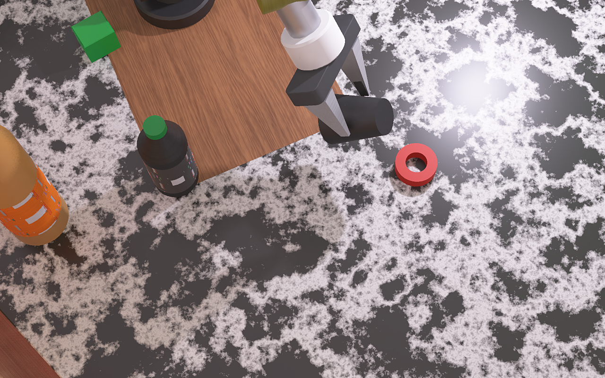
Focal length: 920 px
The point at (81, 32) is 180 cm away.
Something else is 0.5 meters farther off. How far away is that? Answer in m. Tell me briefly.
Going by the figure you gave, it's 2.3 meters.
